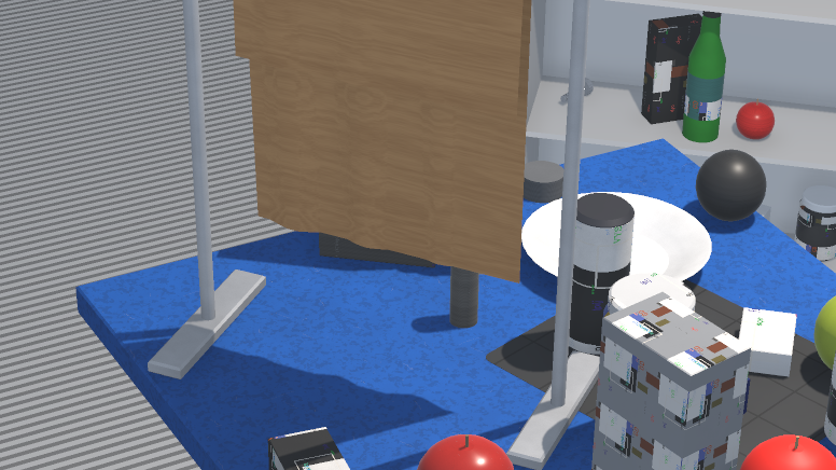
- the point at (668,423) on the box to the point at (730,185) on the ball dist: 49 centimeters.
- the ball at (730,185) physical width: 6 centimeters.
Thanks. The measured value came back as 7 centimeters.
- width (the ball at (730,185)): 7 centimeters.
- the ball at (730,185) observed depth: 220 centimeters.
